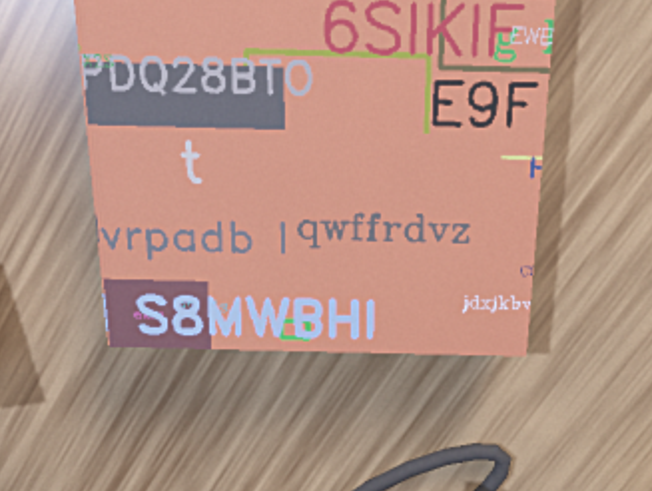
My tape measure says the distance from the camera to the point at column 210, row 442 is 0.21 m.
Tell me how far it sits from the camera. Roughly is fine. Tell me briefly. The z-distance from the camera to the point at column 210, row 442 is 0.21 m.
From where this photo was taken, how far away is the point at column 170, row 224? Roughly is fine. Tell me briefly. The point at column 170, row 224 sits 0.18 m from the camera.
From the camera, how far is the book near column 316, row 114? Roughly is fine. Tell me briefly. The book near column 316, row 114 has a depth from the camera of 0.17 m.
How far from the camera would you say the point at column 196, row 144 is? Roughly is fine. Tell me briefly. In camera coordinates, the point at column 196, row 144 has a depth of 0.17 m.
